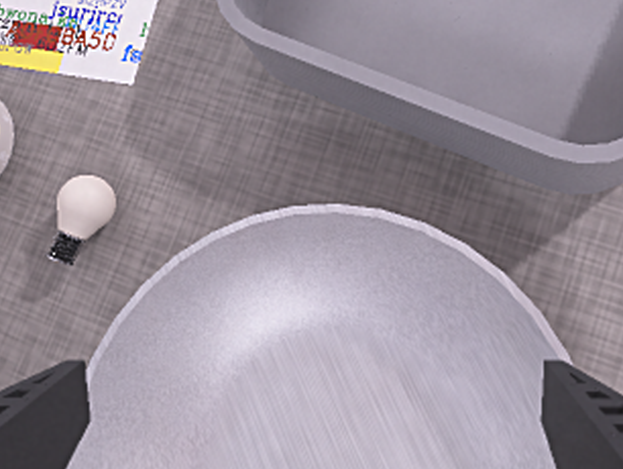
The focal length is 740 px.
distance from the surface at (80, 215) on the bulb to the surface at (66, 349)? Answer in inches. 2.3 in
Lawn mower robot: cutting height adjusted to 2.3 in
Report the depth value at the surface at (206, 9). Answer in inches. 13 in
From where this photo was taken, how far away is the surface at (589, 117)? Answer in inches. 10.9 in
